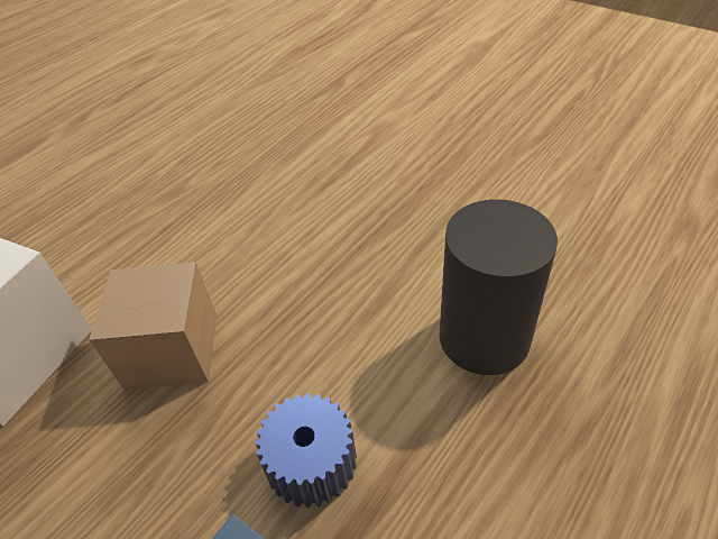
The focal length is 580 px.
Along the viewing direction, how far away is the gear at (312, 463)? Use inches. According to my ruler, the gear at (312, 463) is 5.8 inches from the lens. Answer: 5.8 inches
